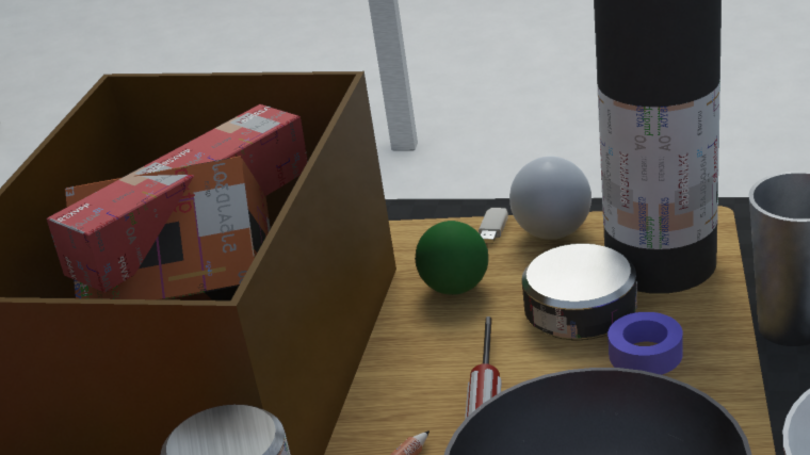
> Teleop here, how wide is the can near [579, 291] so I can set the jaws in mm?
82mm
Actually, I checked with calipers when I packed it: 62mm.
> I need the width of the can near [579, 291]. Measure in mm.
62mm
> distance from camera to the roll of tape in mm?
702mm
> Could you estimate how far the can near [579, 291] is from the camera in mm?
701mm
